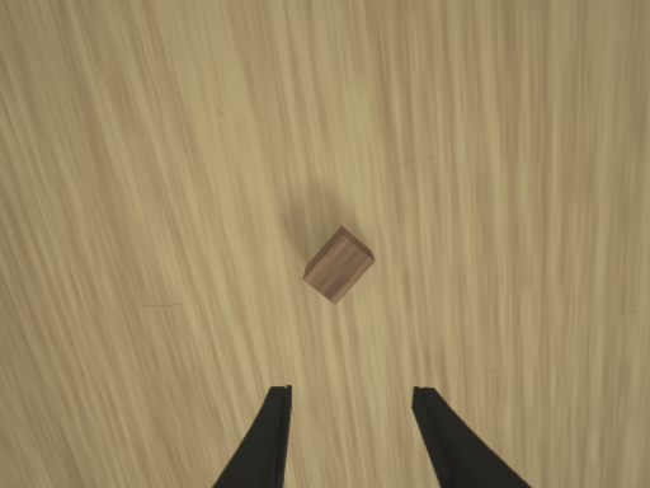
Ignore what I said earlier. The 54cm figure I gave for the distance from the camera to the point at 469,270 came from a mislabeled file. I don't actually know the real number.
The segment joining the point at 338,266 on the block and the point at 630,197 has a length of 17cm.
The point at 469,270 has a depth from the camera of 22cm.
